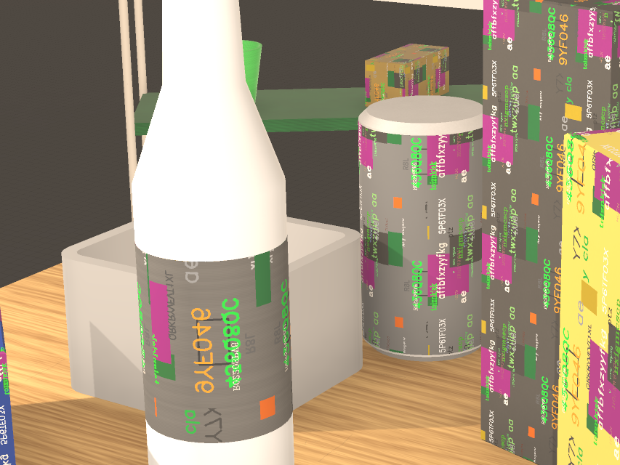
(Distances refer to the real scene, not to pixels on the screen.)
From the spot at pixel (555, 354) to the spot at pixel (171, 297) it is 167 millimetres.
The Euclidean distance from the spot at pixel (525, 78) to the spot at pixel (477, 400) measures 180 millimetres.
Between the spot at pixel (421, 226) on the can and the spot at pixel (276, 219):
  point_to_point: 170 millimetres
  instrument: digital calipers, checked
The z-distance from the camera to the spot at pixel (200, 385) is 620 millimetres.
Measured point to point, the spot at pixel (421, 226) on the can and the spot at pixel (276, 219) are 170 millimetres apart.
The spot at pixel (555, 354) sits 666 millimetres from the camera.
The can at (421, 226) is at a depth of 773 millimetres.
